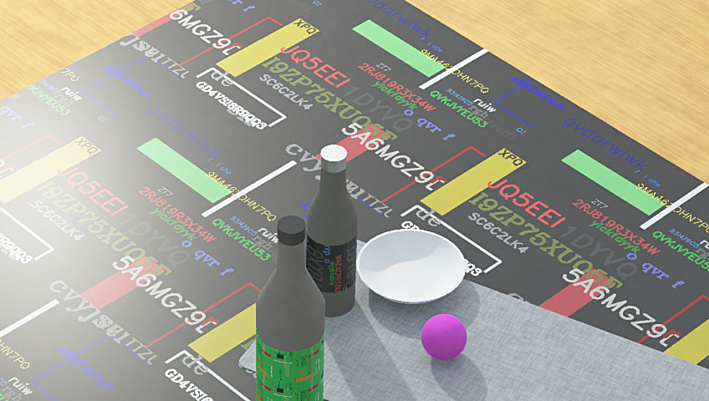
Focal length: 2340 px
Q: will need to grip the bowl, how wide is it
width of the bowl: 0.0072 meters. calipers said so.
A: I think there's been a mix-up: it looks like 0.13 meters, not 0.0072 meters.
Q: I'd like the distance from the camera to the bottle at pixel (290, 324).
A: Its depth is about 2.53 meters.
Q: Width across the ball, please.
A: Just about 0.05 meters.
